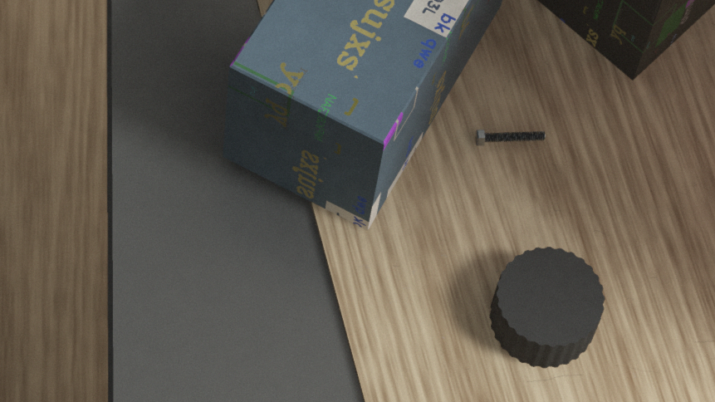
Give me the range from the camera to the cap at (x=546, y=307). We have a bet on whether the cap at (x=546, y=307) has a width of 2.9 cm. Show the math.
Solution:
Physical size ≈ 4.0 cm
Opposite edges: (496, 289), (597, 325)
Size in pixels = √((597 - 496)² + (325 - 289)²) = 107 px
Focal length ≈ 2400 px
Distance = focal length · physical size / size in pixels = 2400 · 4.0 / 107 = 89.7 cm
